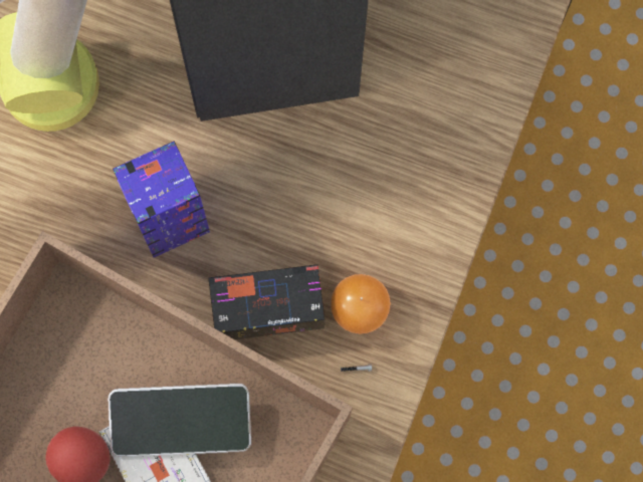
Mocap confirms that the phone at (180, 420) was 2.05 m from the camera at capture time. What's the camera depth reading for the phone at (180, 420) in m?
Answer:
The camera is 2.05 m from the phone at (180, 420).
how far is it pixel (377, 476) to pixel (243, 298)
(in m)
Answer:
Straight line: 0.26 m.
